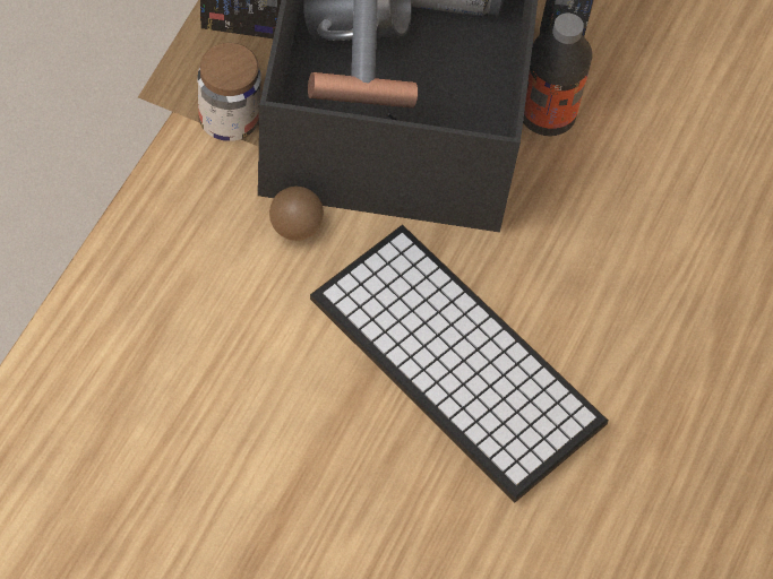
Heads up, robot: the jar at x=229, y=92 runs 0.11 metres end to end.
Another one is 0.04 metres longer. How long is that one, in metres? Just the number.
0.15
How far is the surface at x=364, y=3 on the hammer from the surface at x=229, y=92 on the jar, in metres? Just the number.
0.17
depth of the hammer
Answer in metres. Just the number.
2.07
